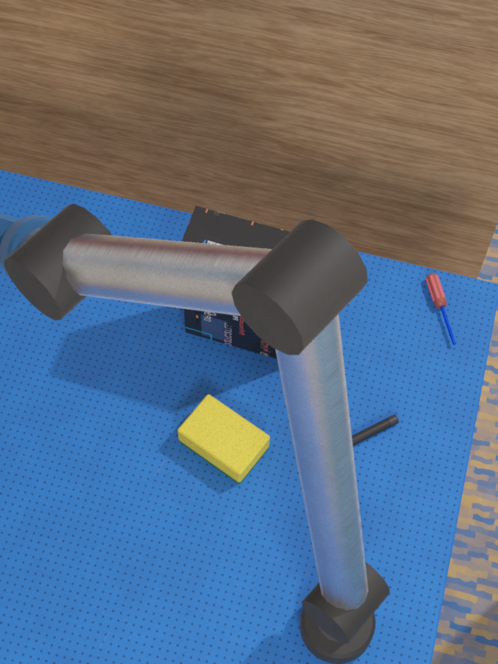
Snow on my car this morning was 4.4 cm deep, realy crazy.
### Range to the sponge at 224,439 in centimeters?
Approx. 145.8 cm.

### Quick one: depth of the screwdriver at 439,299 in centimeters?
Approx. 158.4 cm.

